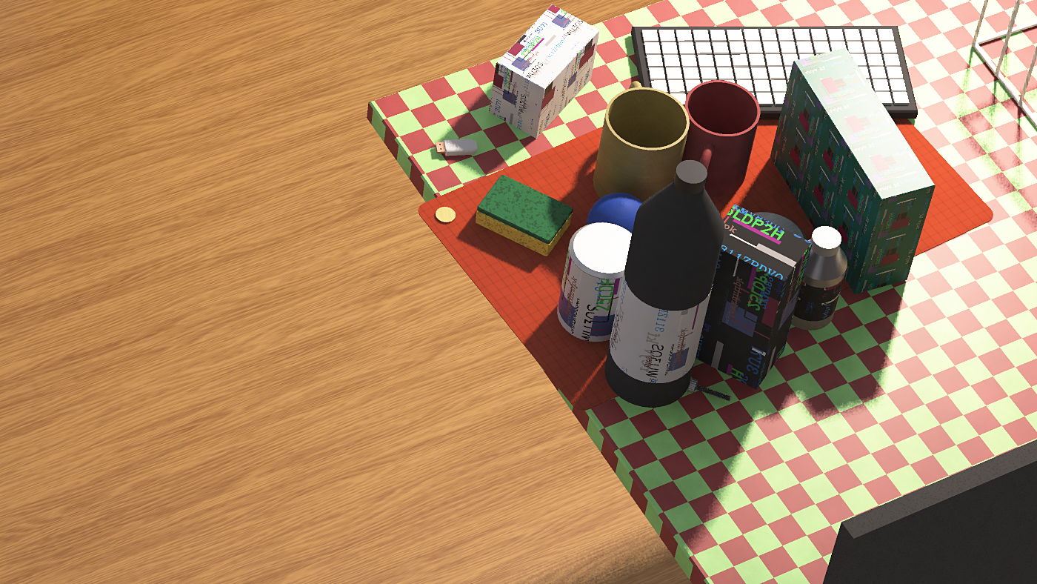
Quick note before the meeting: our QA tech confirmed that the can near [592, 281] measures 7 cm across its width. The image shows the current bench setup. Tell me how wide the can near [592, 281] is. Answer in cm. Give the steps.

Physical size ≈ 7.0 cm (your figure)
No estimate is needed, so the answer is 7.0 cm.
